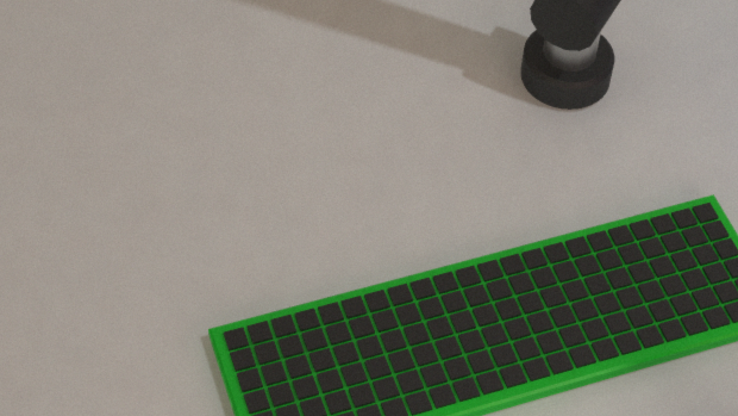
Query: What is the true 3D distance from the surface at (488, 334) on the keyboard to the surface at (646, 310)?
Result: 0.13 metres.
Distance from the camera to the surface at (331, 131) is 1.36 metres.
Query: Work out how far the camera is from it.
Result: 1.36 metres.
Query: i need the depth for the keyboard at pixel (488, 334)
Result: 1.22 metres.
